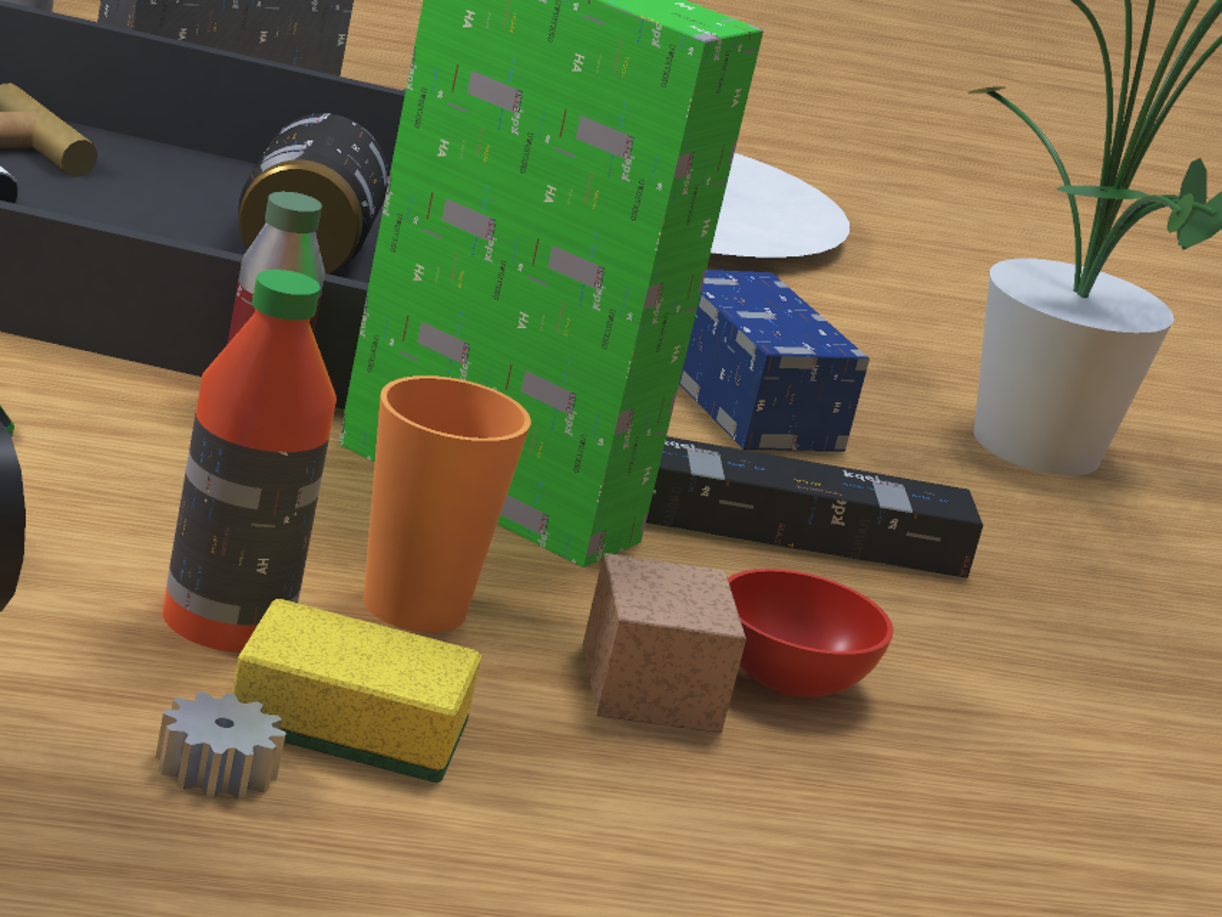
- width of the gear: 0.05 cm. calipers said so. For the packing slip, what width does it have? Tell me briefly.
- That 0.05 cm doesn't fit this picture. I'd estimate 0.05 m.
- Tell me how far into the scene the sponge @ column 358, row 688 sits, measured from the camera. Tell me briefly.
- About 1.33 m from the camera.
